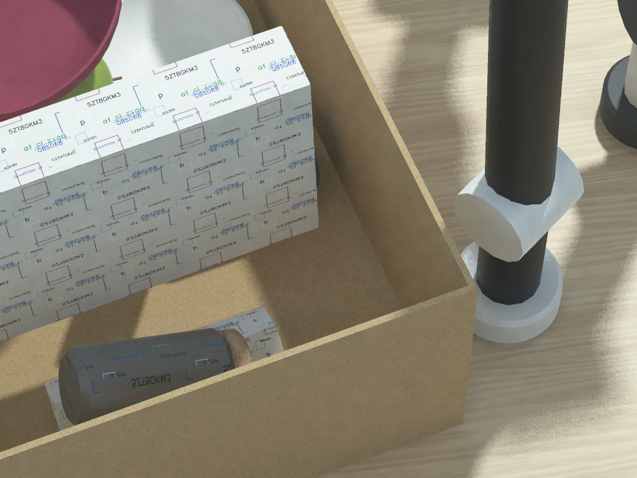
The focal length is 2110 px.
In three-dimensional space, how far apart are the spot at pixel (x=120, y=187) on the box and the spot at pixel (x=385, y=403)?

0.9 ft

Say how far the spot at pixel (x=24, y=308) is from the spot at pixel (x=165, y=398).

0.6 ft

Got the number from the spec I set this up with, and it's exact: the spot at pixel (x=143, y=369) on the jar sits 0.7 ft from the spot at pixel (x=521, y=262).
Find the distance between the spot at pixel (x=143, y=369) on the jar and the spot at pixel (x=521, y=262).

0.7 ft

